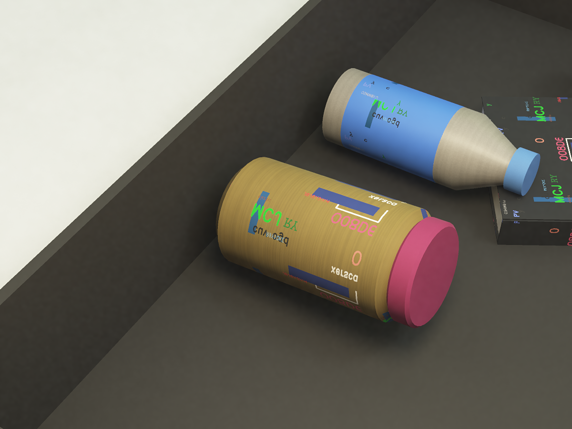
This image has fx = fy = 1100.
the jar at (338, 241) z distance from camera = 63.8 cm
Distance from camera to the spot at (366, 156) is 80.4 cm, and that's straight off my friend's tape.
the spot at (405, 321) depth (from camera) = 63.7 cm
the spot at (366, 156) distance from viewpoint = 80.4 cm
